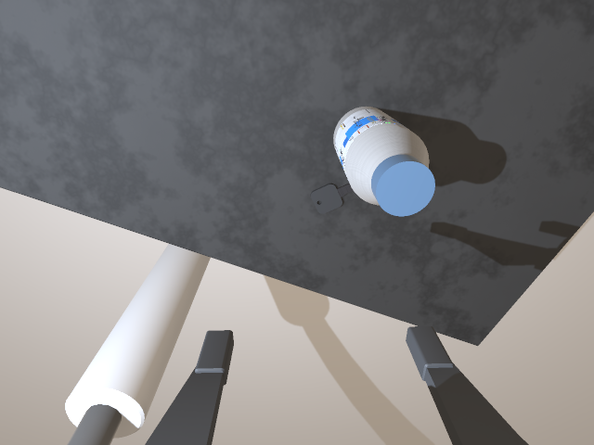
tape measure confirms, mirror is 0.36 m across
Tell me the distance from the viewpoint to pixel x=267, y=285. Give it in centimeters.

around 145.6 cm

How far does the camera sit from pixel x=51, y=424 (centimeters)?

around 183.9 cm

